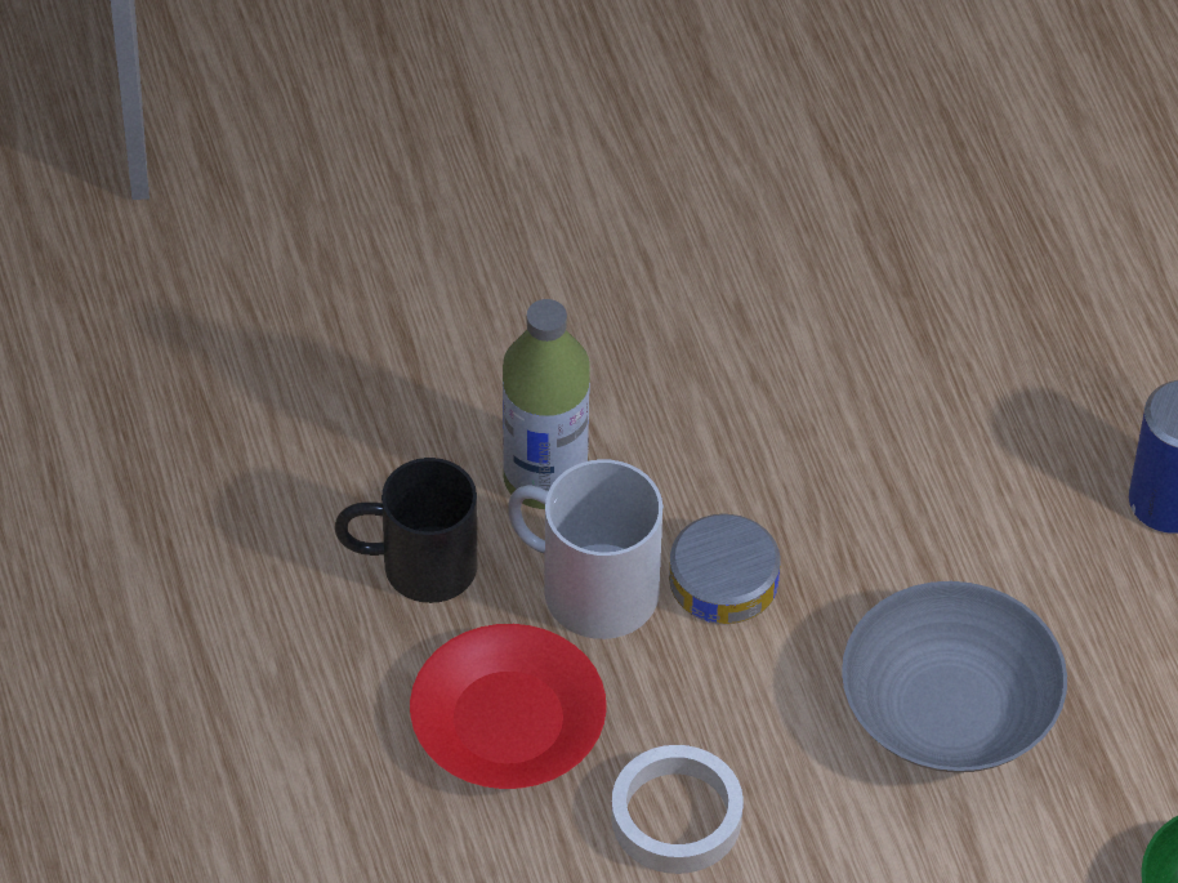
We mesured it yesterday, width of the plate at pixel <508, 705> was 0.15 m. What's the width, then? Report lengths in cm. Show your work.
Real size = 15.0 cm (given)
So the width is 15.0 cm.
